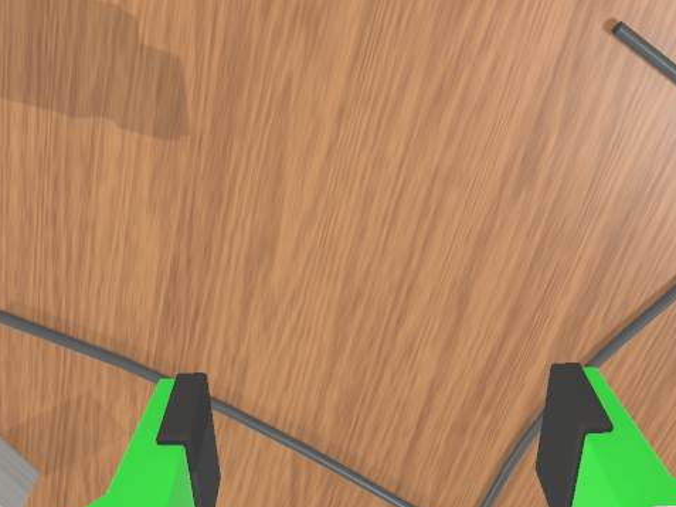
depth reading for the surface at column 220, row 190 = 23 centimeters
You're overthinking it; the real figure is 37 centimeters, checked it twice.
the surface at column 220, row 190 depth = 37 centimeters
